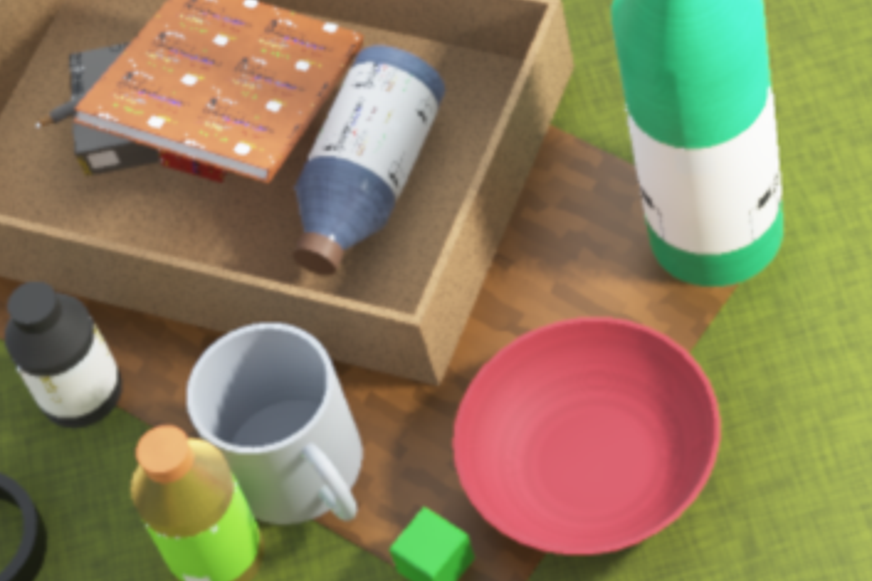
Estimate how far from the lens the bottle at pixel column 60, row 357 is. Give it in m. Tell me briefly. The bottle at pixel column 60, row 357 sits 1.6 meters from the camera.
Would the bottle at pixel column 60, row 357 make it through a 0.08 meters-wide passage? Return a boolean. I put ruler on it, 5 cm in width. true
